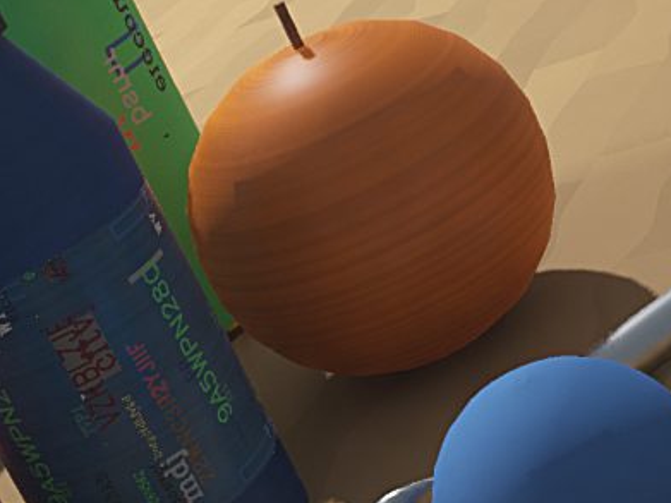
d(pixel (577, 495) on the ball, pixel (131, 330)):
105mm.
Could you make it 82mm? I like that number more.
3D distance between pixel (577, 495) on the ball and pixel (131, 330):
105mm.
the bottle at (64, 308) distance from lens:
328mm.
